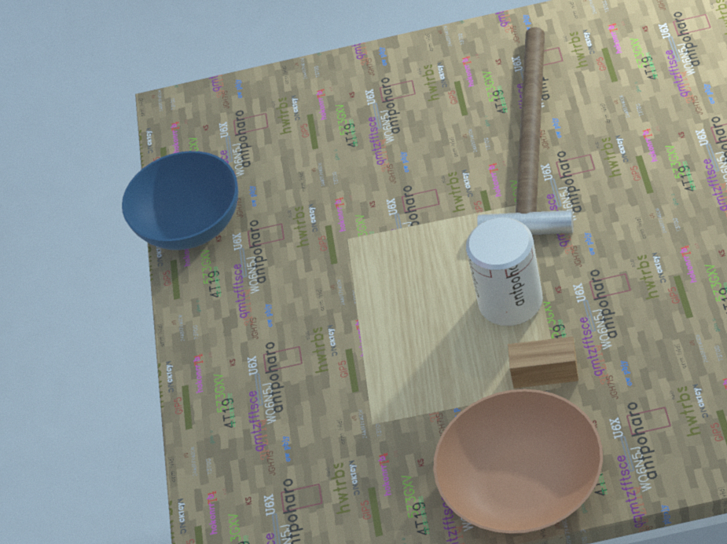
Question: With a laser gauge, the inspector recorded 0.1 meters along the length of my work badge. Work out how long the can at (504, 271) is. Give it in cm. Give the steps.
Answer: Distance: about 200.3 cm
Edge pixels: (494, 218), (515, 324)
Apparent span = sqrt((515 - 494)^2 + (324 - 218)^2) = 108 px
Focal length: about 1800 px
Real span = distance * apparent span / focal length = 200.3 * 108 / 1800 = 12.0 cm
